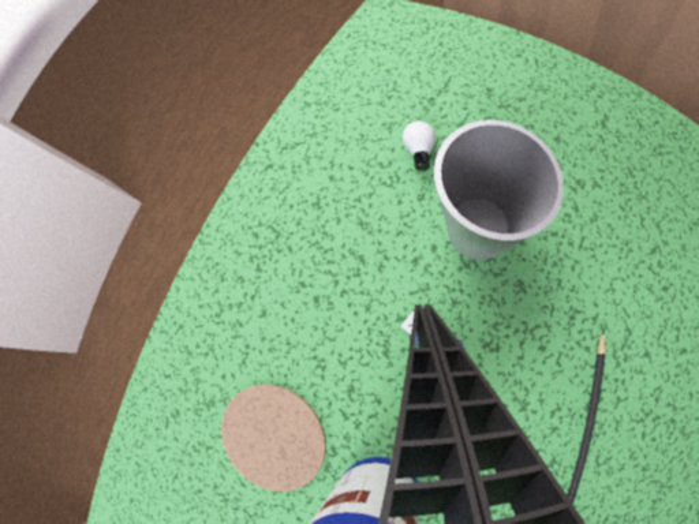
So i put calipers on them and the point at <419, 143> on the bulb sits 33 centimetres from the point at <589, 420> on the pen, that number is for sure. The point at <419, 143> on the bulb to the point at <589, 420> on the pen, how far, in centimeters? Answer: From the point at <419, 143> on the bulb to the point at <589, 420> on the pen it is 33 centimetres.
